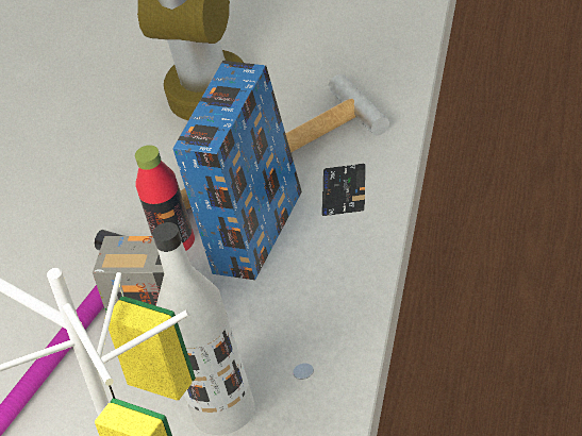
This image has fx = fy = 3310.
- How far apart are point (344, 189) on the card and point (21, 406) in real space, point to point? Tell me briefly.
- Approximately 0.5 meters.
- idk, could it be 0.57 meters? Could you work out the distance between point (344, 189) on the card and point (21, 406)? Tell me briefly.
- About 0.5 meters apart.
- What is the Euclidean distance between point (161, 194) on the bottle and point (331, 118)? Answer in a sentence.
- They're about 0.28 meters apart.
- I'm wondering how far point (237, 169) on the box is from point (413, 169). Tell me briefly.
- Straight line: 0.28 meters.
